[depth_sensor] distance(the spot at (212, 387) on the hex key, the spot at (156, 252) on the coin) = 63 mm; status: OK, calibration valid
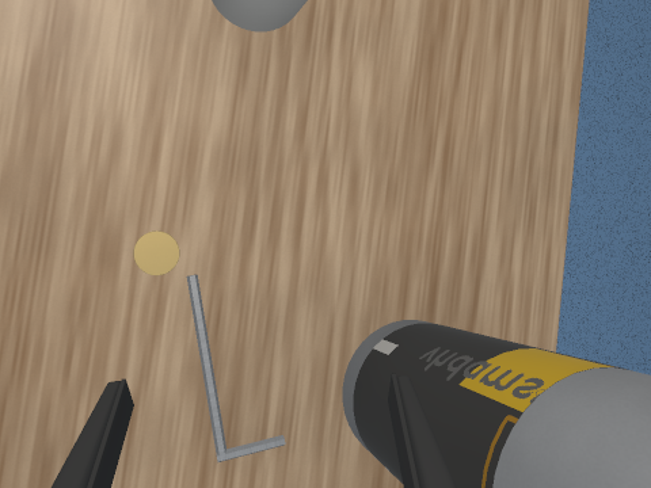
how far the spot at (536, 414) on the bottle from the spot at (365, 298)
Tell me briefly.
Straight line: 122 mm.
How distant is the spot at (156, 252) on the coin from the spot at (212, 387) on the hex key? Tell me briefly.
The stated value is 63 mm.
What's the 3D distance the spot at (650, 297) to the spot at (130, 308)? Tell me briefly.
1512 mm
